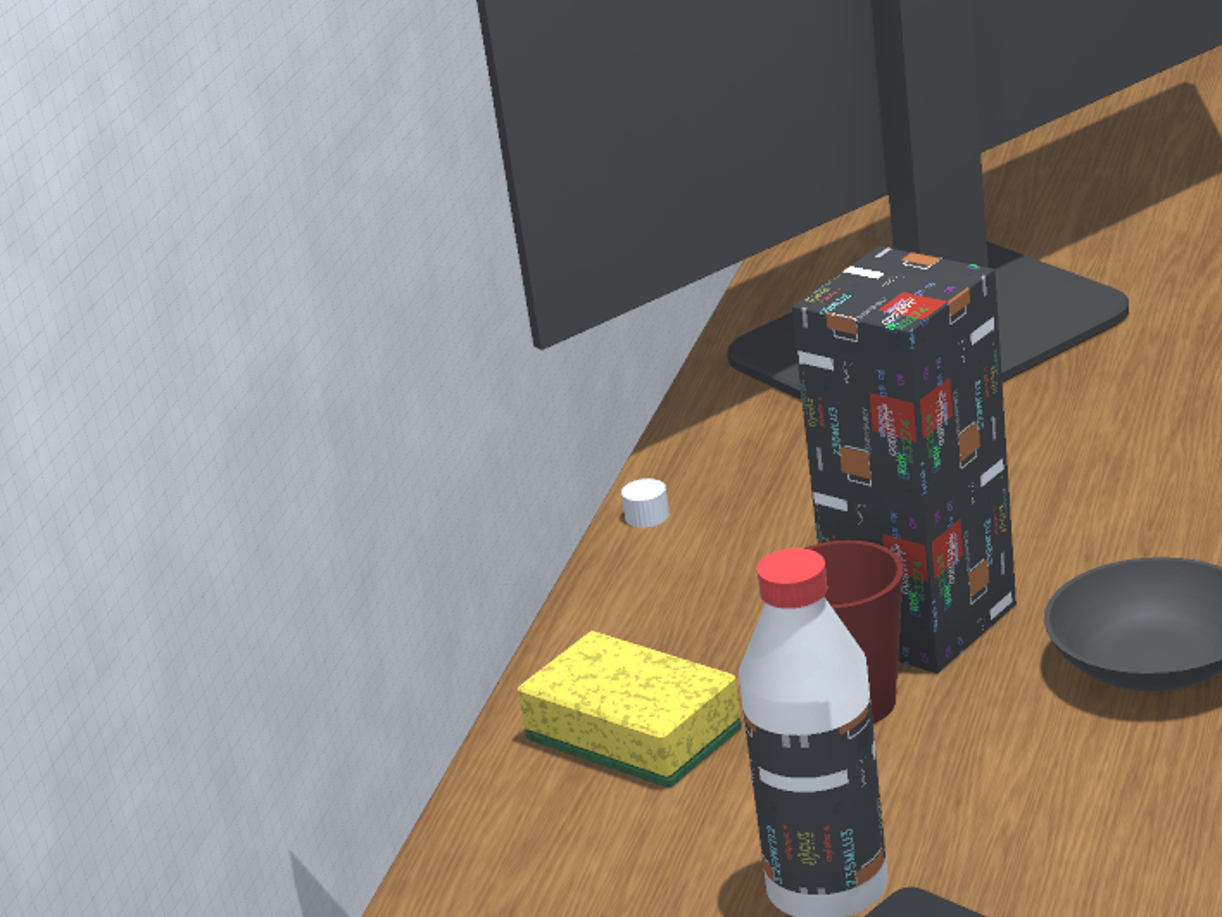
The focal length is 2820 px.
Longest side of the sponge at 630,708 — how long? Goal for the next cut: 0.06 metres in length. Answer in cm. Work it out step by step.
Distance from the camera ≈ 144.8 cm
Edge pixels: (533, 675), (726, 740)
Size in the image = sqrt((726 - 533)^2 + (740 - 675)^2) = 204 px
Physical size = distance from the camera * size in the image / focal length = 144.8 * 204 / 2820 = 10.5 cm
